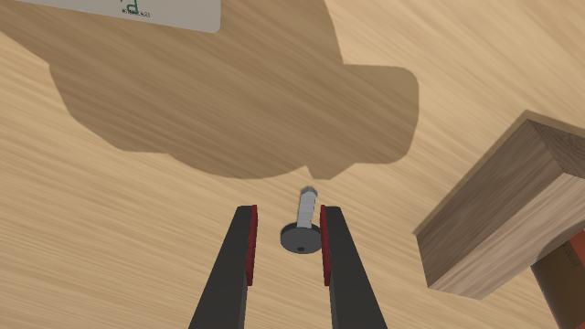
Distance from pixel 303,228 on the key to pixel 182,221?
6.3 centimetres

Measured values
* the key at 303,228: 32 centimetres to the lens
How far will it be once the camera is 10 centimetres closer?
22 centimetres

